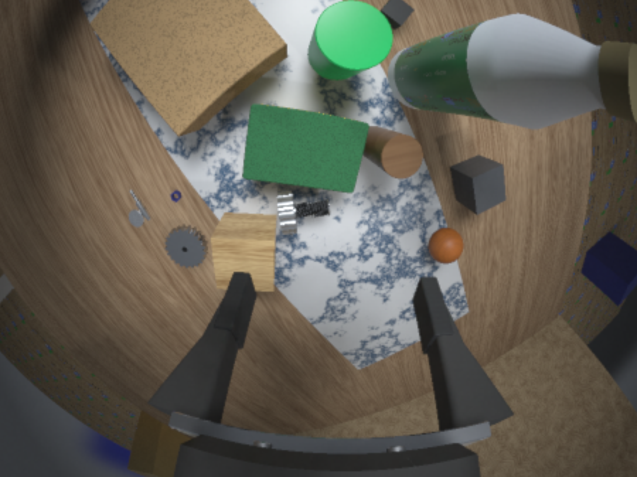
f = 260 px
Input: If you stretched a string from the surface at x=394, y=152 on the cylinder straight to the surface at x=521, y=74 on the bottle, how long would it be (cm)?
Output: 9.8 centimeters
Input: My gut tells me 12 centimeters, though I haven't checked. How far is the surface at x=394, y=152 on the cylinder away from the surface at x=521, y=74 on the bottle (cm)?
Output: 9.8 centimeters
